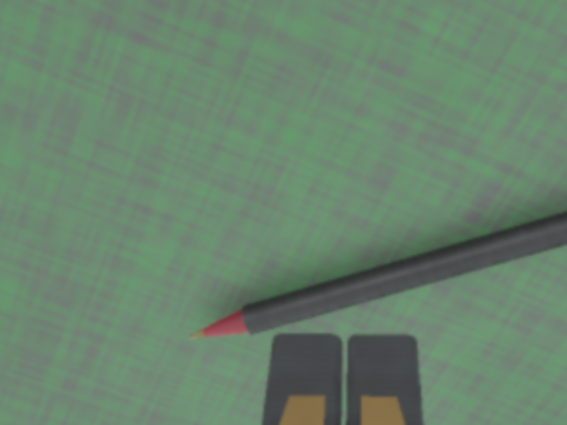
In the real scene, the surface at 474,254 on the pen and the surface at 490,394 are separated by 51 mm, point to point.
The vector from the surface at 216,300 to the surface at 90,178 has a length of 44 mm.
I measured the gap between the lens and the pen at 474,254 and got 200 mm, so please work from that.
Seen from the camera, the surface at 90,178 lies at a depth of 206 mm.
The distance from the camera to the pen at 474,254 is 200 mm.
